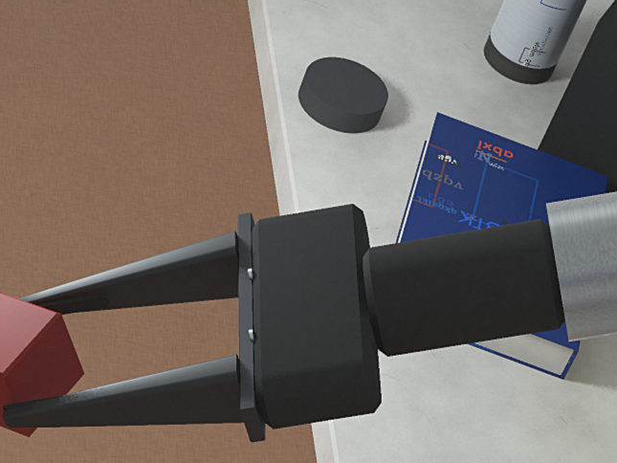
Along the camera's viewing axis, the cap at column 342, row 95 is 1.46 m out.
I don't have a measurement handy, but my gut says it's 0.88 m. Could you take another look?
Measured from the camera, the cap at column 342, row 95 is 1.46 m away.
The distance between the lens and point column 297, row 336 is 0.83 m.
